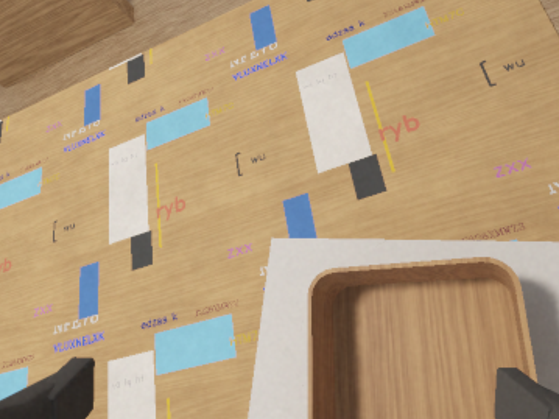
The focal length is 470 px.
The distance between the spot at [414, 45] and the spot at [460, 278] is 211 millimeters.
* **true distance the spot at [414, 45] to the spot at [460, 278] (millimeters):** 211
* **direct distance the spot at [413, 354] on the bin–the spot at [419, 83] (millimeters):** 222
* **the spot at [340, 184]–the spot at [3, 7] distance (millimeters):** 1609
